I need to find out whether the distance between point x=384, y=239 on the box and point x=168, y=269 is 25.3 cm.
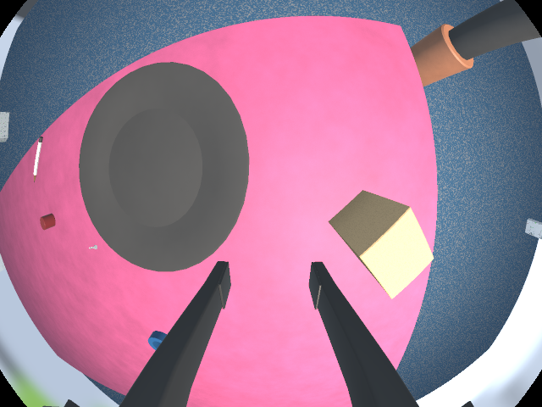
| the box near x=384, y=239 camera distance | 13.1 cm |
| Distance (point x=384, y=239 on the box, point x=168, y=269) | 23.4 cm |
